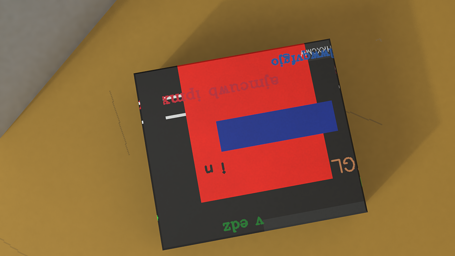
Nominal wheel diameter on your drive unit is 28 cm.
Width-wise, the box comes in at 8.4 cm.
